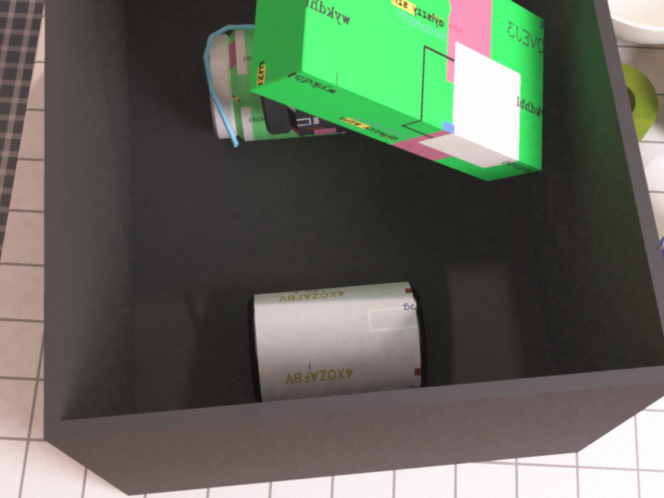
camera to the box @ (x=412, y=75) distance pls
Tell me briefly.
The box @ (x=412, y=75) is at a depth of 20 in.
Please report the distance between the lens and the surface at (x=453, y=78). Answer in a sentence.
Along the camera's viewing axis, the surface at (x=453, y=78) is 20.9 in out.
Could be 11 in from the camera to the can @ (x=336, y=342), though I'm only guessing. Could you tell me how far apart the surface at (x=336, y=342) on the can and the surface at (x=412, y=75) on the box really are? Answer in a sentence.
The straight-line distance between the surface at (x=336, y=342) on the can and the surface at (x=412, y=75) on the box is 7.6 in.
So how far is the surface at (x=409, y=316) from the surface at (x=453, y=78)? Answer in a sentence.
A string stretched from the surface at (x=409, y=316) to the surface at (x=453, y=78) would measure 6.6 in.
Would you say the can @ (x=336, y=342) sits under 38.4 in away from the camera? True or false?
true
